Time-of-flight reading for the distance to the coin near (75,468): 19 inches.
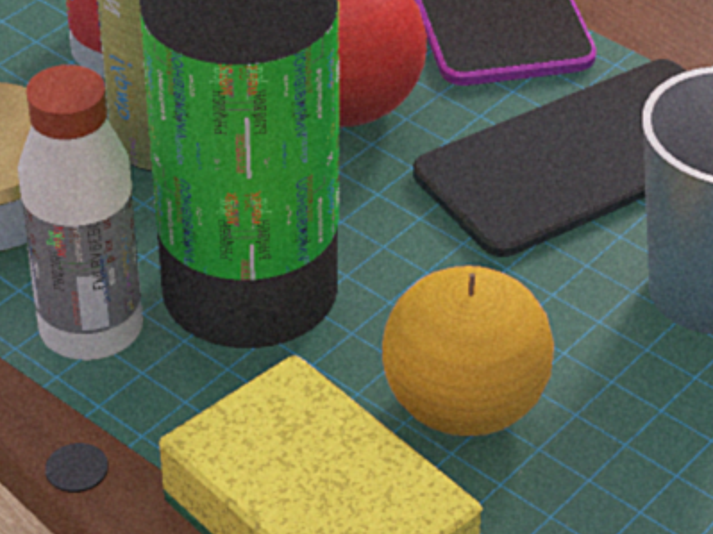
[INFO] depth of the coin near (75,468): 19 inches
